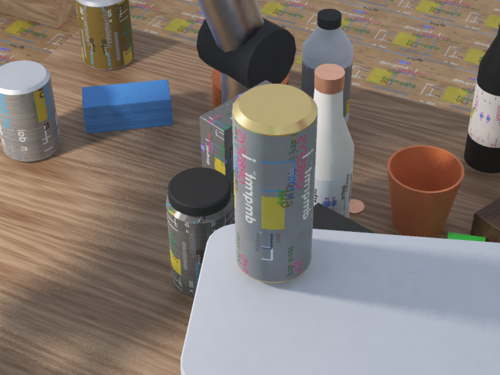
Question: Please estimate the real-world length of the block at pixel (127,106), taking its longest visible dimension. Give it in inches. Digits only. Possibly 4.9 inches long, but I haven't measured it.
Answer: 4.4

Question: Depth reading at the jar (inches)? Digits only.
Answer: 38

